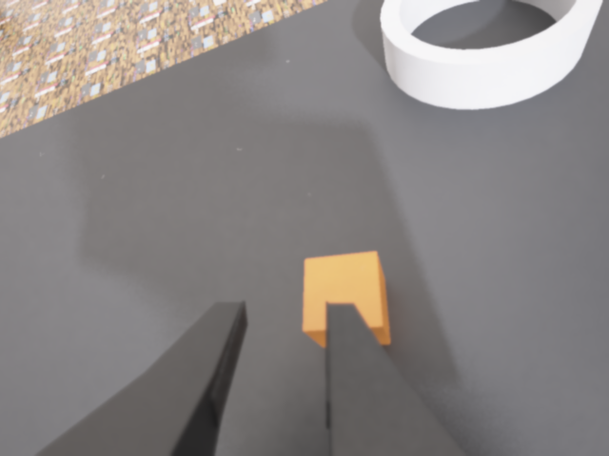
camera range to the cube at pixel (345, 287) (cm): 11
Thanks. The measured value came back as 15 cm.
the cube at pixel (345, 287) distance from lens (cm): 15
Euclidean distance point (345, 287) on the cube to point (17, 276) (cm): 25
